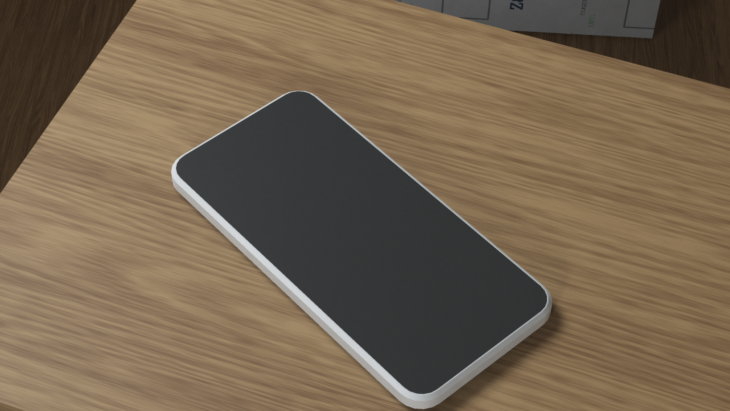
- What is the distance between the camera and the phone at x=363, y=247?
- roughly 58.4 cm
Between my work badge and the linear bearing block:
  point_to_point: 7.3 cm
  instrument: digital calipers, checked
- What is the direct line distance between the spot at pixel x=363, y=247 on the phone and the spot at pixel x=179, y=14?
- roughly 16 cm
